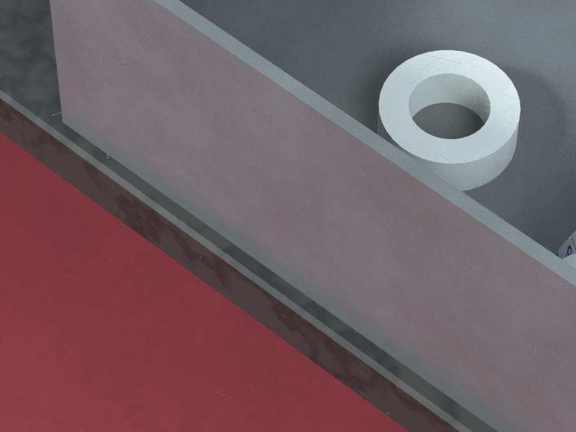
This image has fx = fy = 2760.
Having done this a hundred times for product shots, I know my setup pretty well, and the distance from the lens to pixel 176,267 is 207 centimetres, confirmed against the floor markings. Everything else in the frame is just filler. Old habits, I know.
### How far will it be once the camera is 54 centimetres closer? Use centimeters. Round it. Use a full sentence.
That comes to 153 centimetres.

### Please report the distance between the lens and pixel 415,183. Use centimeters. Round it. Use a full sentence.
Pixel 415,183 is at a depth of 94 centimetres.

